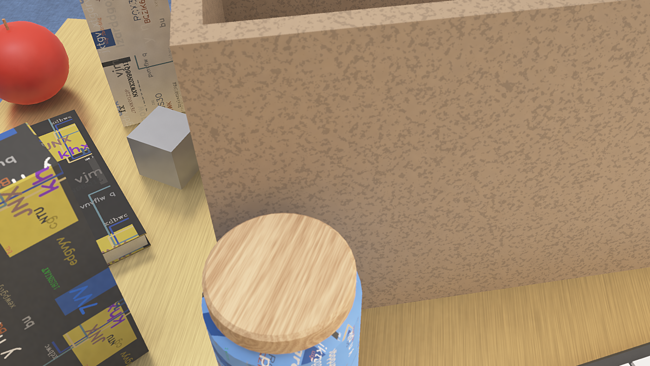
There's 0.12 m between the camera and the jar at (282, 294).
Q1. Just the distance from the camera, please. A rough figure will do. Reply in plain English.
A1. Relative to the camera, the jar at (282, 294) sits at a depth of 0.12 m.

